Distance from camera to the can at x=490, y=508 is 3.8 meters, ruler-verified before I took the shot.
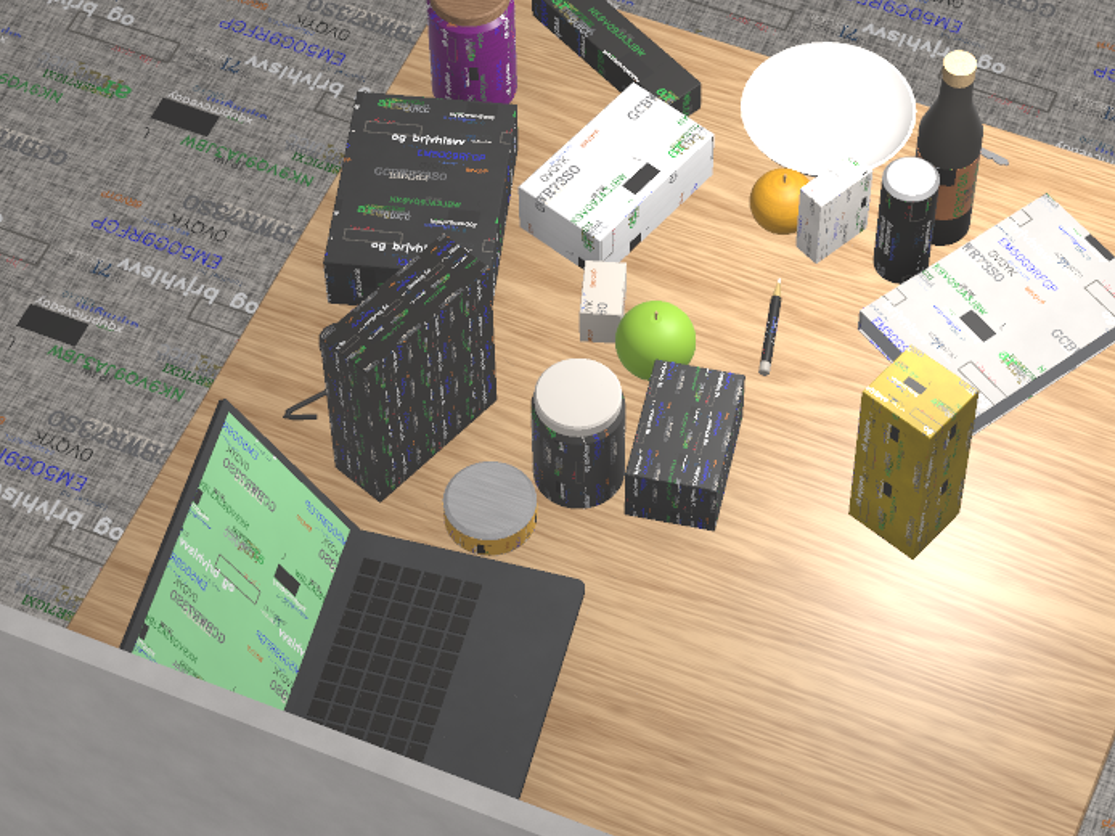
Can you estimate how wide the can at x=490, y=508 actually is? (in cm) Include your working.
Distance = 380.0 cm, as given
Opposite edges: (444, 508), (535, 508)
Size in pixels = 535 - 444 = 91 px
Focal length ~ 3300 px
Real size = distance * size in pixels / focal length = 380.0 * 91 / 3300 = 10.5 cm
